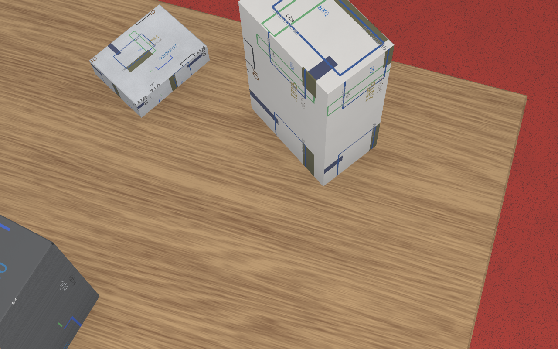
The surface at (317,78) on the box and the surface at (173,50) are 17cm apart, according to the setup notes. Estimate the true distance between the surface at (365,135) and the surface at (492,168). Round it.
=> ~9cm
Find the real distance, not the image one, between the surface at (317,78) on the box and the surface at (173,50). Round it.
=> 17cm
